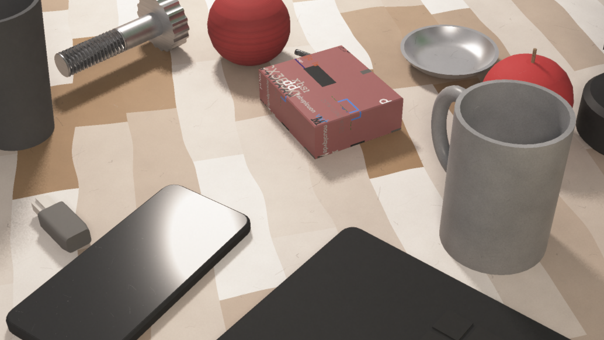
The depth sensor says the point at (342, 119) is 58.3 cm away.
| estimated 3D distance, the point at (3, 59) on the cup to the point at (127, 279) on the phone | 17.1 cm |
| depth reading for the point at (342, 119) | 58.3 cm |
